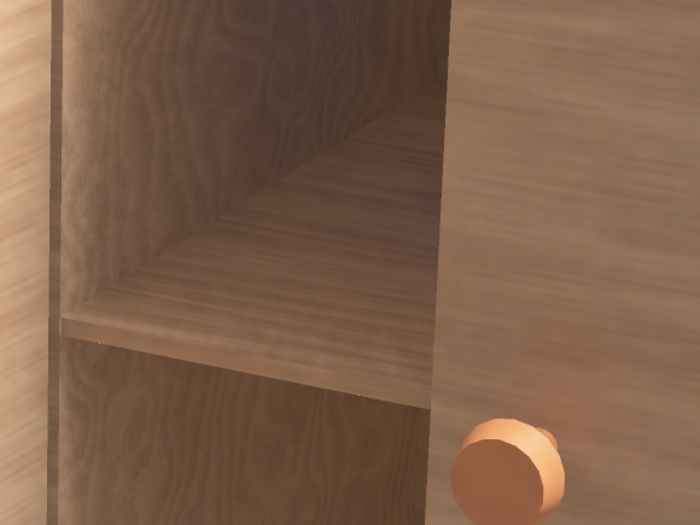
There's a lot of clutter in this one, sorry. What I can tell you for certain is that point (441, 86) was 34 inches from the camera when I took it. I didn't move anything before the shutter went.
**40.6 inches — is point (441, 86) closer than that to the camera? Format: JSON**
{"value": true}

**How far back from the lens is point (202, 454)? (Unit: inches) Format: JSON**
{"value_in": 30.3}

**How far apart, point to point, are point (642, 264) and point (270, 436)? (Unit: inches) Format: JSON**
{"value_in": 8.1}

